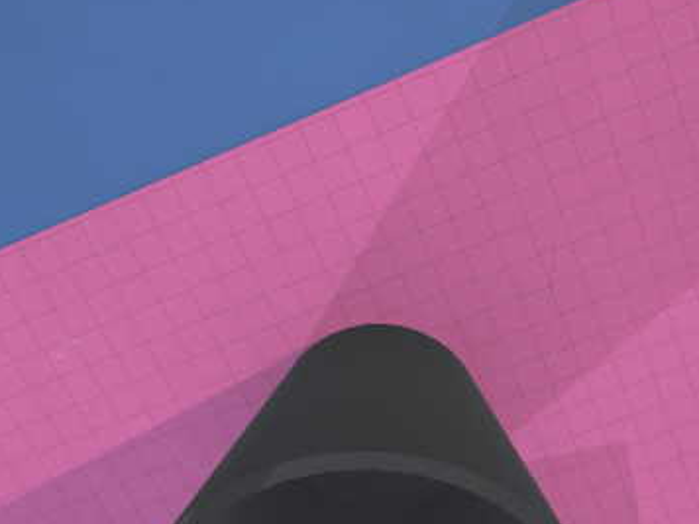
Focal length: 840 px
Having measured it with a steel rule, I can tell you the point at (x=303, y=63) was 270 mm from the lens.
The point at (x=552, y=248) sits 278 mm from the camera.
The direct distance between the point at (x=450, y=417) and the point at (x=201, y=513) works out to 62 mm.
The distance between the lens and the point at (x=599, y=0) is 259 mm.
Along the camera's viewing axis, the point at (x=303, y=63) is 270 mm out.
